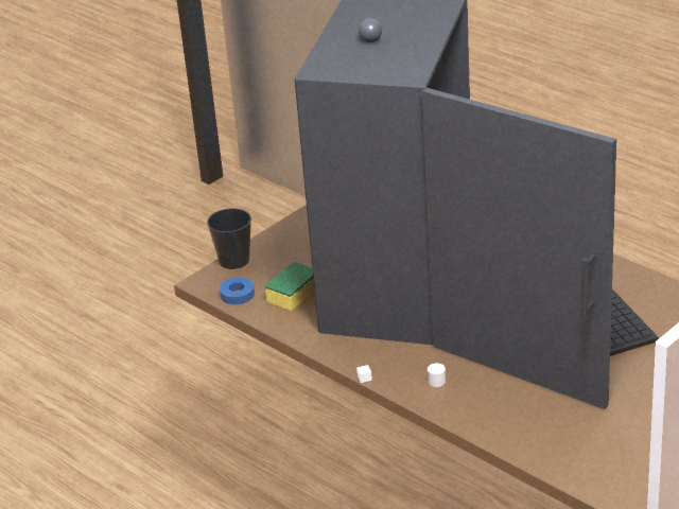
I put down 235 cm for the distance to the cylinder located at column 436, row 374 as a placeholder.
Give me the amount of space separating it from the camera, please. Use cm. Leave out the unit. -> 296
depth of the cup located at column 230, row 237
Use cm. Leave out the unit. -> 328
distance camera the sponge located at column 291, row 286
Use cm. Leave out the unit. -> 320
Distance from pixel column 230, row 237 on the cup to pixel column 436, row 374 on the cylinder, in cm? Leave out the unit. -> 57
